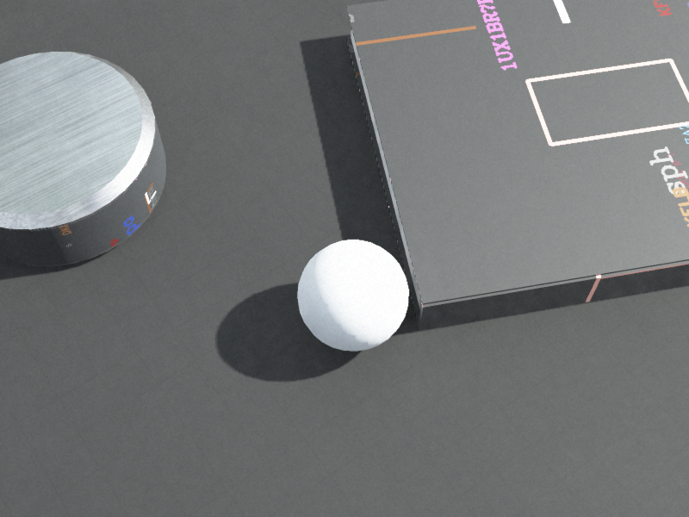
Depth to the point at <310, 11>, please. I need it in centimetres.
43.3 centimetres.
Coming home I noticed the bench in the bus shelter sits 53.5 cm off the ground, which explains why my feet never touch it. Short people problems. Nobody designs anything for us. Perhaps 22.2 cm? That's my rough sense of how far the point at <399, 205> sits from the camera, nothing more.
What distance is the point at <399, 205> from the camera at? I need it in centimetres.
35.6 centimetres.
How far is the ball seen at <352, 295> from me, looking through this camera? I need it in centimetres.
31.6 centimetres.
